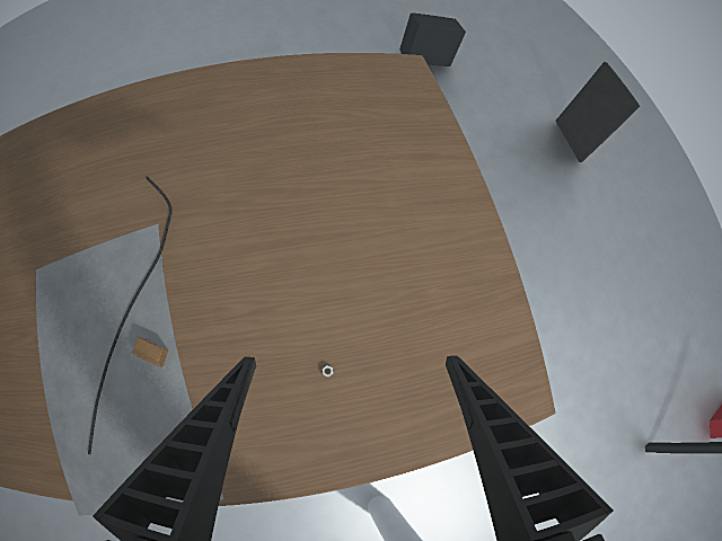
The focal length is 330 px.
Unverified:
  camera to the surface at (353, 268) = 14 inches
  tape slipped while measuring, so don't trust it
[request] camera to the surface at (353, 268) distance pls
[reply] 18 inches
